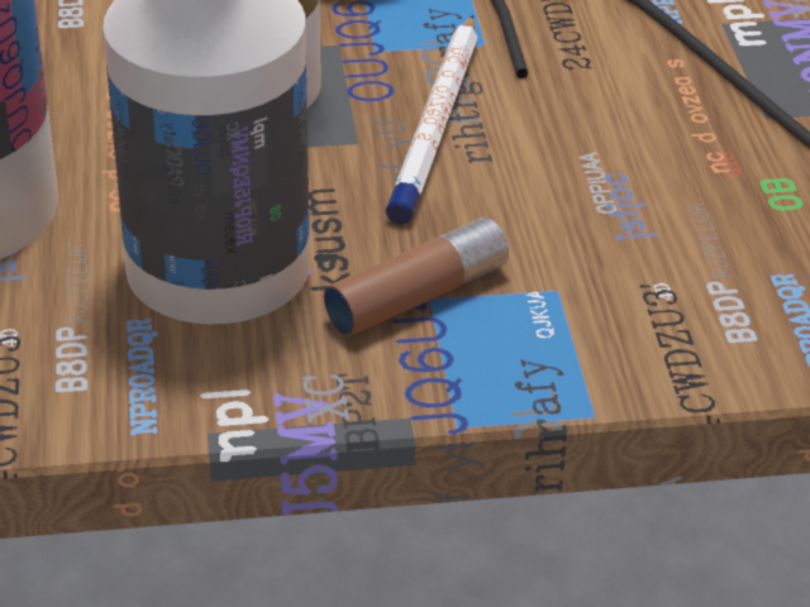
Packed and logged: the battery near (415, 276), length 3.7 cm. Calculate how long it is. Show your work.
Actual size ≈ 3.7 cm (as stated)
No estimate is needed, so the answer is 3.7 cm.
